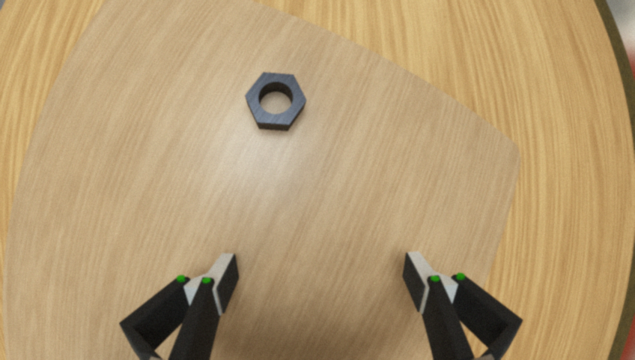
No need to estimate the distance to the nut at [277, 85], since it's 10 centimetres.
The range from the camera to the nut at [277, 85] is 10 centimetres.
